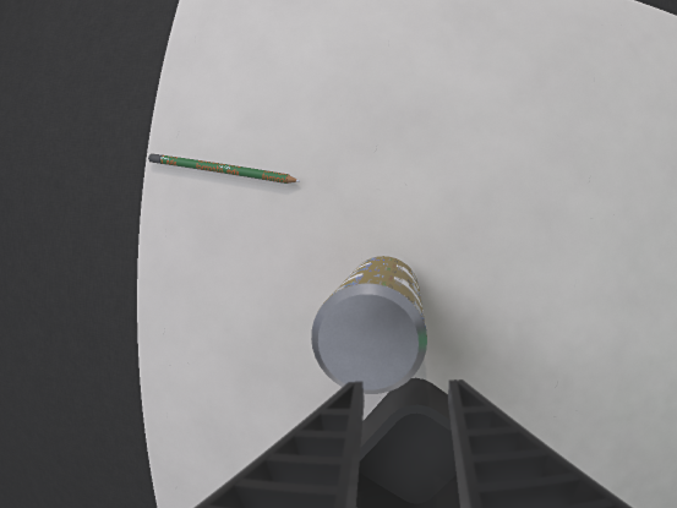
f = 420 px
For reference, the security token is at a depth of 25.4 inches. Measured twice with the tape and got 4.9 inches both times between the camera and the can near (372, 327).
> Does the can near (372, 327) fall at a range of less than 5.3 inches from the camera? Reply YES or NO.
YES
